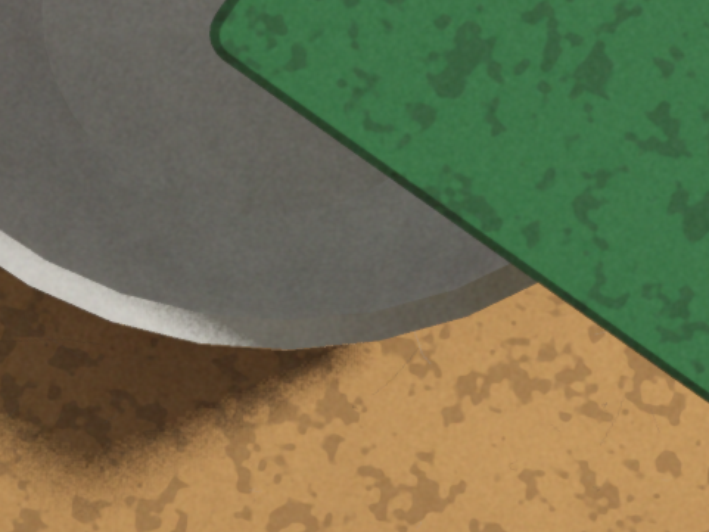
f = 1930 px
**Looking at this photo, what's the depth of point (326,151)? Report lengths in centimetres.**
23.2 cm, roughly.

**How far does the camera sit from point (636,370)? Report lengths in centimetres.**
About 23.2 cm from the camera.

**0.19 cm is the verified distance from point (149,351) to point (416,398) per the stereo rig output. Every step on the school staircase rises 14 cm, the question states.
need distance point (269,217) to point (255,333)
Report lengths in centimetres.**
Close to 4 cm.

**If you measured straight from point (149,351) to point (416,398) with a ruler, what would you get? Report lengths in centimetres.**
About 3.2 cm, going by the photo. Is 0.19 cm a typo?

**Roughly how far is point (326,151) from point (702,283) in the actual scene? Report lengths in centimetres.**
They're about 7.7 cm apart.

